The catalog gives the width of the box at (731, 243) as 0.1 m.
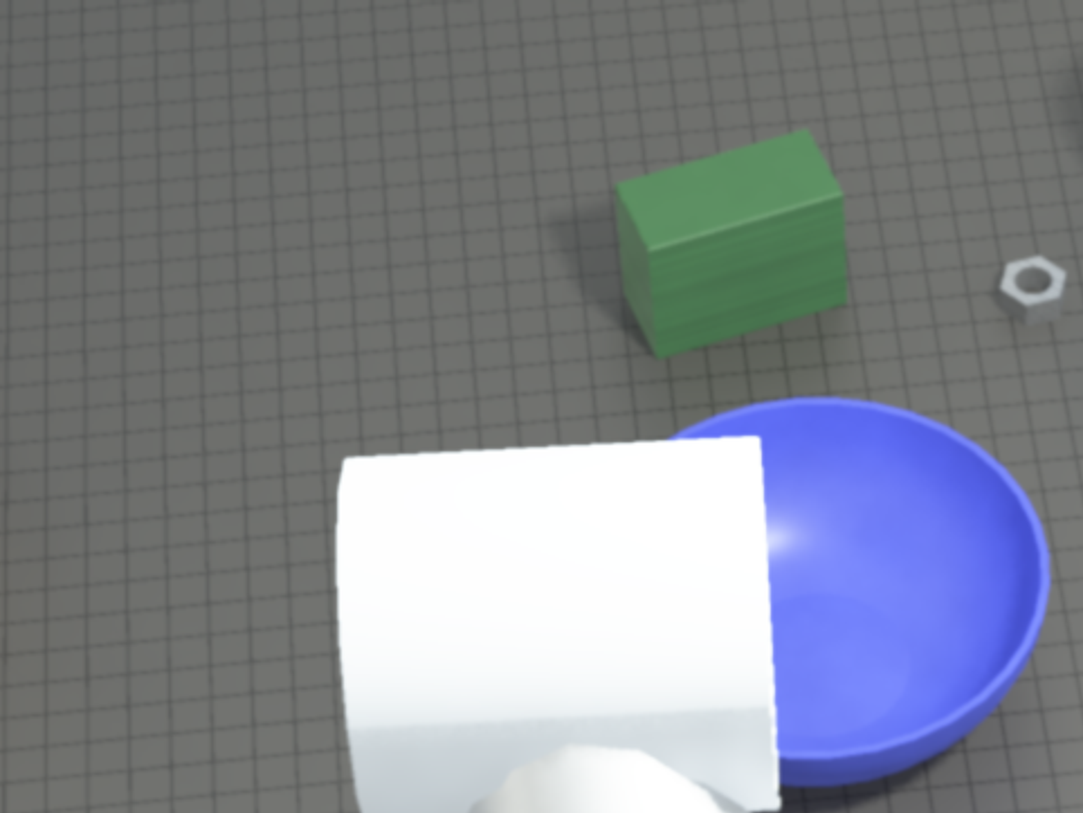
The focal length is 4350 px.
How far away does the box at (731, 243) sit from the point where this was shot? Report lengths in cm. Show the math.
Actual span ≈ 10.0 cm (given)
Opposite edges: (622, 275), (844, 211)
Apparent span = √((844 − 622)² + (275 − 211)²) = 231 px
Depth = focal length × actual span ÷ apparent span = 4350 × 10.0 ÷ 231 = 188.3 cm
